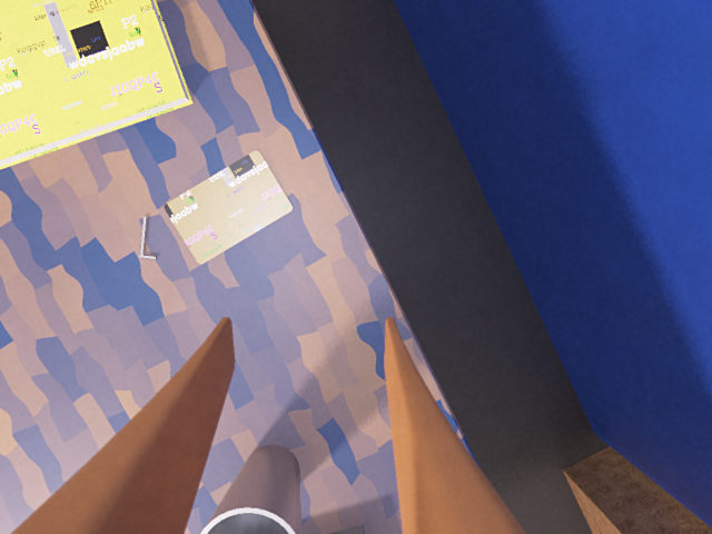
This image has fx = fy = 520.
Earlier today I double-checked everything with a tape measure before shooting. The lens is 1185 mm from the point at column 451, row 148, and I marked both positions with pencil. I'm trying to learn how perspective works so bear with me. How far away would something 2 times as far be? 2370 mm.
